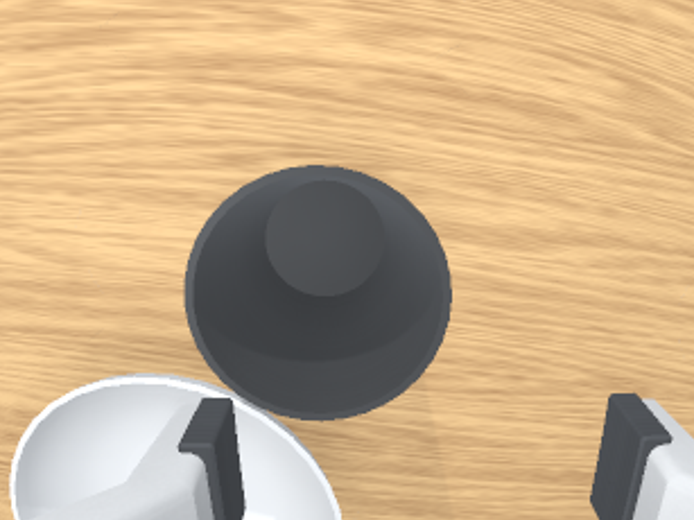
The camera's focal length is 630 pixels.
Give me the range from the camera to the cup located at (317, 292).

29.7 cm

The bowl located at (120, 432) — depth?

31.4 cm

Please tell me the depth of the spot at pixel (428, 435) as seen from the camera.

32.1 cm

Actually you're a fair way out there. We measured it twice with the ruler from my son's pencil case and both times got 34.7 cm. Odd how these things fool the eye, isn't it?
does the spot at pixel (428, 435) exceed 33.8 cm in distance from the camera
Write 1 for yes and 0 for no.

1

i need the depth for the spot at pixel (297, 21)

29.2 cm

